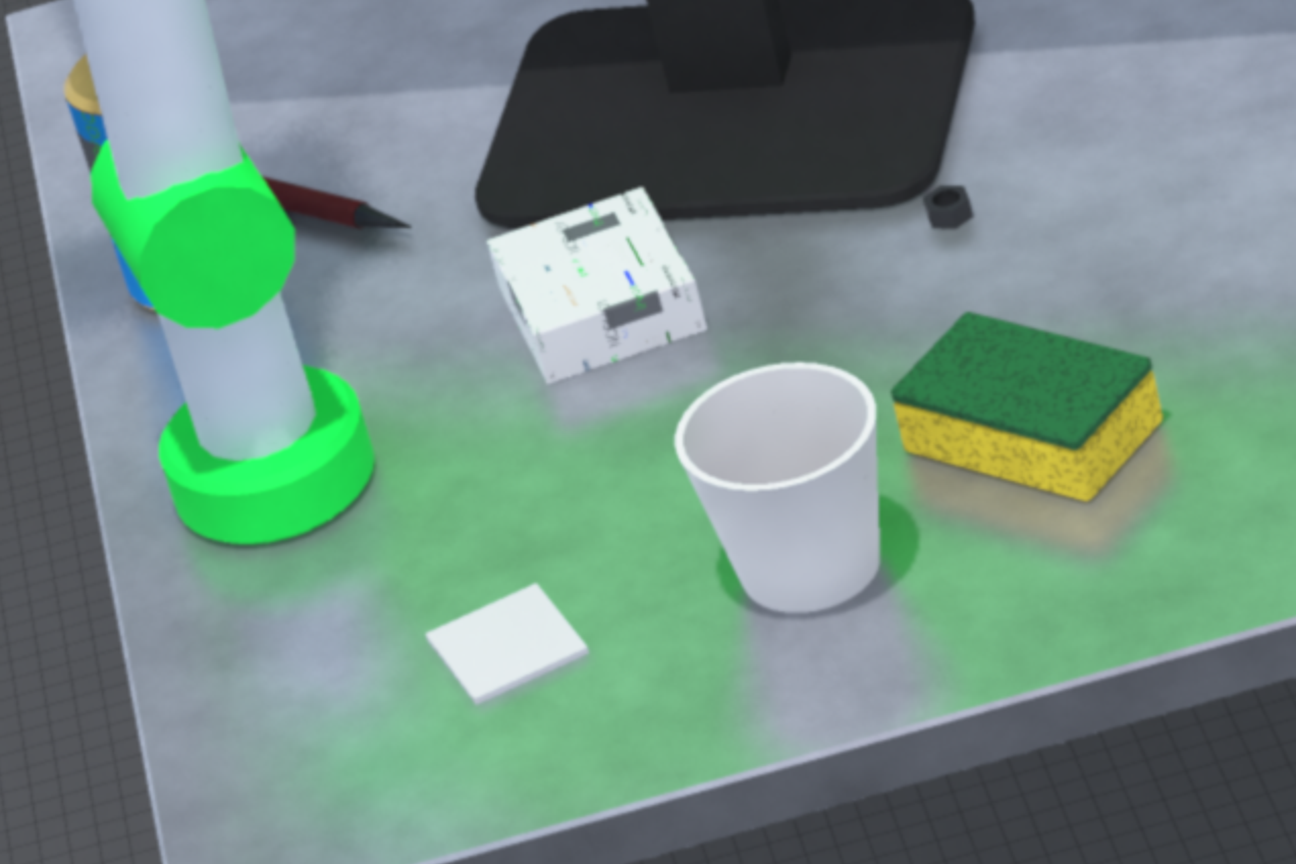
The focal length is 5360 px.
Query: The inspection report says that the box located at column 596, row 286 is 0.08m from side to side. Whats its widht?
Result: 0.08m
